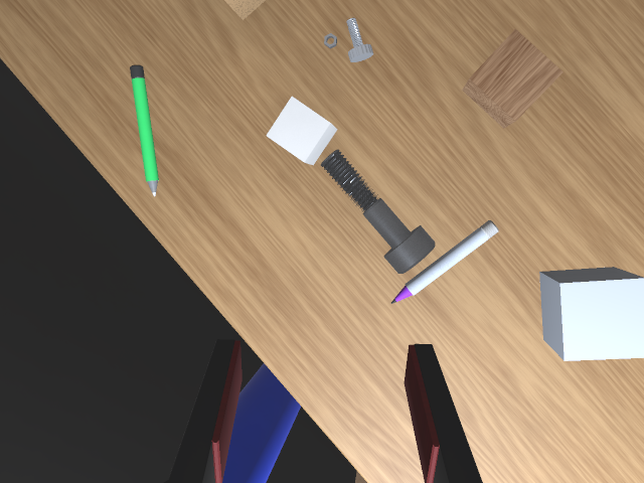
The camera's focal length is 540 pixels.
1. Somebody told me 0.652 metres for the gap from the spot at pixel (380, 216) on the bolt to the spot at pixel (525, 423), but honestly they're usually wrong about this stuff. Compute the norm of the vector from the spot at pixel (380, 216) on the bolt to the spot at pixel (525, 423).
About 0.21 metres.
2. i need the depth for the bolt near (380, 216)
About 0.413 metres.
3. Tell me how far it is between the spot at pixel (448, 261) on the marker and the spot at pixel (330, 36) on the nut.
About 0.203 metres.
